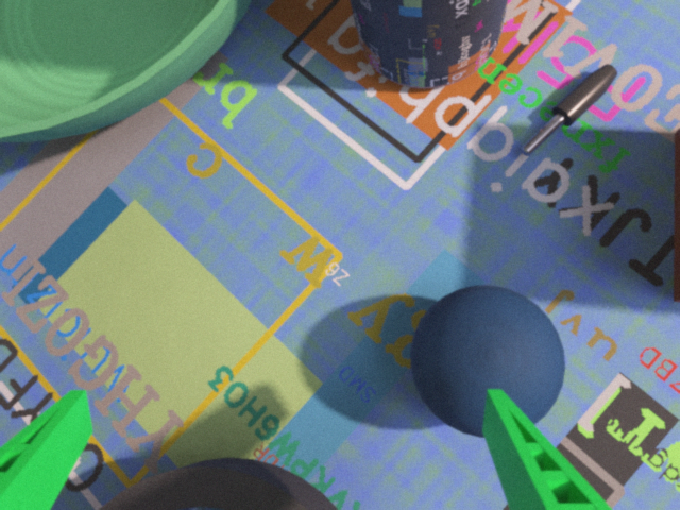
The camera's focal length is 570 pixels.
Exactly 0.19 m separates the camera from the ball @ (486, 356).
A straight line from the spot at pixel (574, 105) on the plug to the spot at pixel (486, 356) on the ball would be 0.13 m long.
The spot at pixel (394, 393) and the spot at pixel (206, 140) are 0.156 m apart.
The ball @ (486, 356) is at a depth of 0.19 m.
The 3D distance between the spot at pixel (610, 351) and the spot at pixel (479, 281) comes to 0.06 m.
